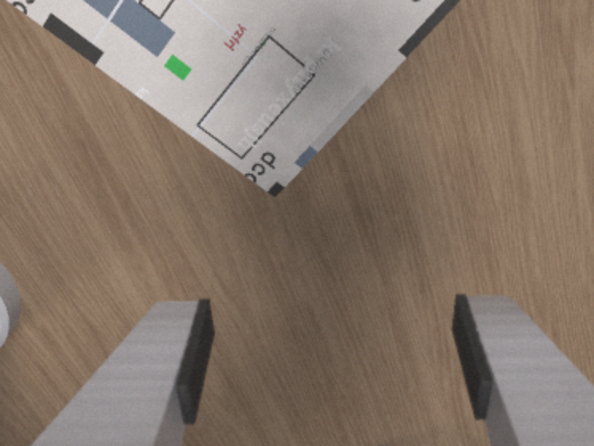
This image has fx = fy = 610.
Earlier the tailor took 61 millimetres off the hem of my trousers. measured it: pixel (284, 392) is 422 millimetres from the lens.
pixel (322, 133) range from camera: 293 millimetres
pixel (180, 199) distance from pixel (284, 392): 160 millimetres
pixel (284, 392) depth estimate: 422 millimetres
